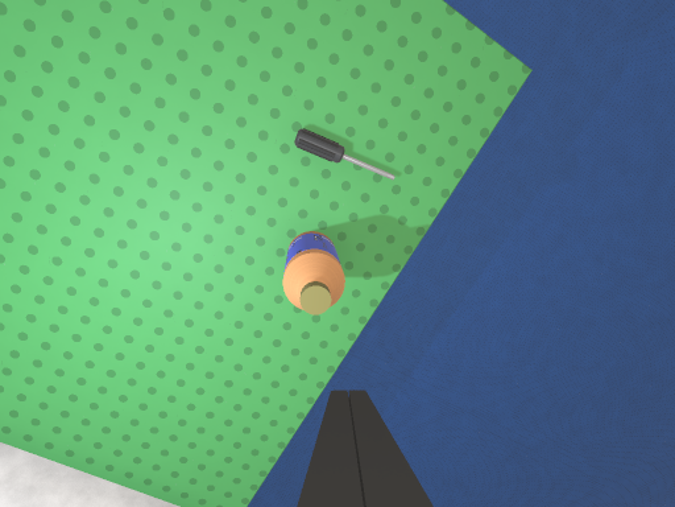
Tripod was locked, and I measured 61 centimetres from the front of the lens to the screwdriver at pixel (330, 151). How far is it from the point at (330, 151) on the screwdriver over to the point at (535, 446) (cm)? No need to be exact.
About 232 centimetres
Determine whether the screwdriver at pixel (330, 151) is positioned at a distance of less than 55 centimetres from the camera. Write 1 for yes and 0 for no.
0
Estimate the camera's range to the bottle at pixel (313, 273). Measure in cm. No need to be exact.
About 50 centimetres
